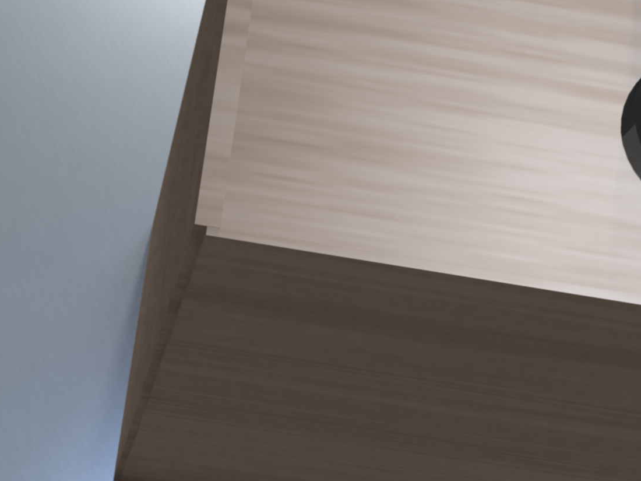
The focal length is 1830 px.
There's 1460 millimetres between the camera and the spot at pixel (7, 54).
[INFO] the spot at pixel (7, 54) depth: 1460 millimetres.
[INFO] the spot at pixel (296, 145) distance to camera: 715 millimetres.
